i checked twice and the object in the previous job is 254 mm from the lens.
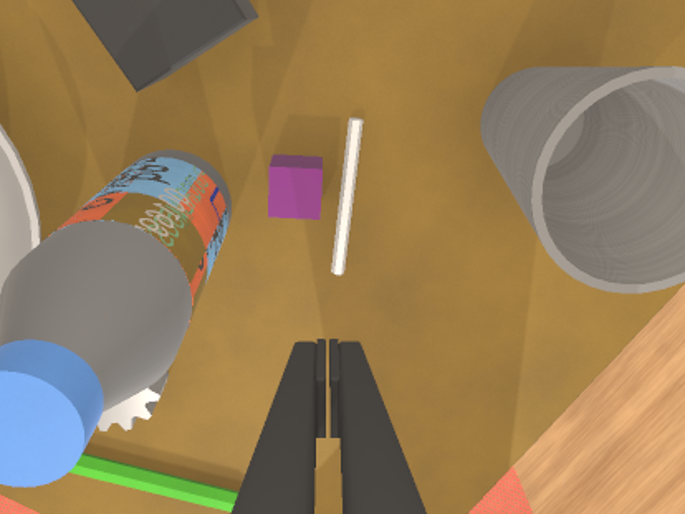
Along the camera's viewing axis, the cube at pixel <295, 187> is 261 mm out.
